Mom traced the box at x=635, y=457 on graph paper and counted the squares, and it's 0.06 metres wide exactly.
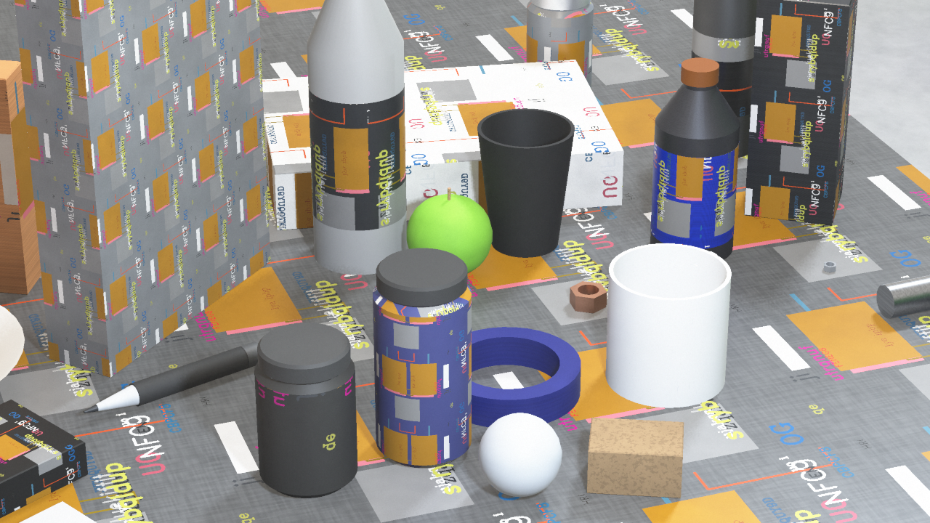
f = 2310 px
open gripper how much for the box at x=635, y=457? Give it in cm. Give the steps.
Physical span ≈ 6.0 cm (your figure)
There's nothing to calculate: the width is 6.0 cm.
